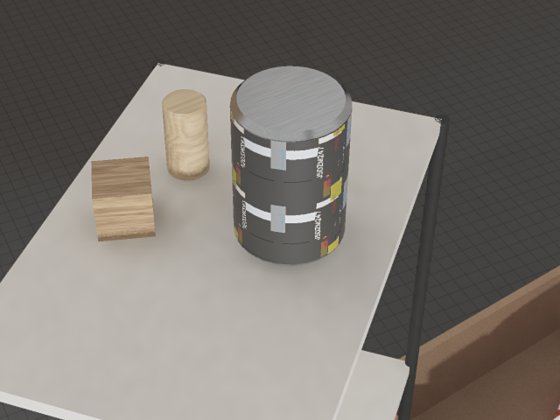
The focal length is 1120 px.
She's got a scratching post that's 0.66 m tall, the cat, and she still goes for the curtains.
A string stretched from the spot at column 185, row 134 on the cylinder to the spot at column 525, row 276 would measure 0.87 m.
